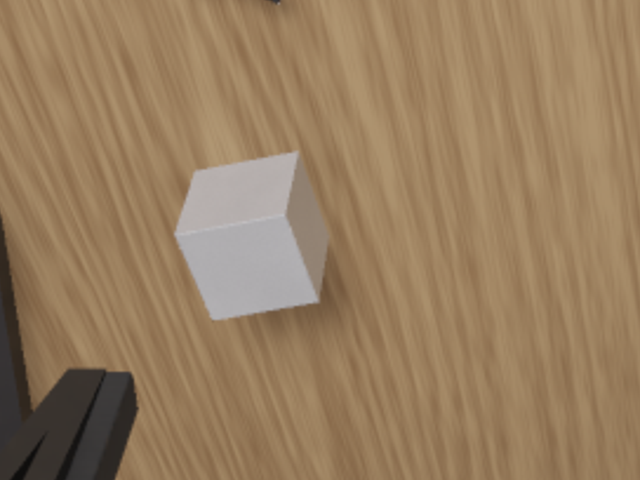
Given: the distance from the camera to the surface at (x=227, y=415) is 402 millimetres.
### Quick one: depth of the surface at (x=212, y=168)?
approximately 346 millimetres

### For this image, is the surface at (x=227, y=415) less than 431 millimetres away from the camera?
yes

